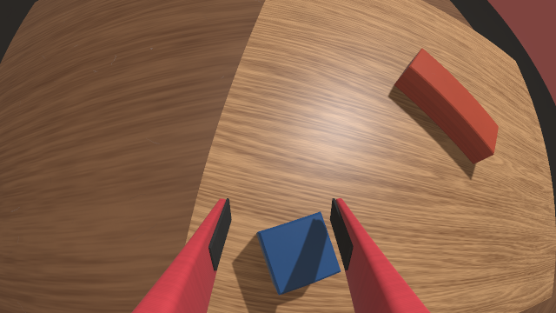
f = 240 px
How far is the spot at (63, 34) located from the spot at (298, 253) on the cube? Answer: 0.347 m
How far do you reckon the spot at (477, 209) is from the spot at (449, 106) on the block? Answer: 0.1 m
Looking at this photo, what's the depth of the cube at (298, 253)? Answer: 0.111 m
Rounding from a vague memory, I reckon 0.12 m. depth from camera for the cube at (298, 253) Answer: 0.111 m
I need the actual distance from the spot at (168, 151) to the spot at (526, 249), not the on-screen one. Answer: 0.386 m
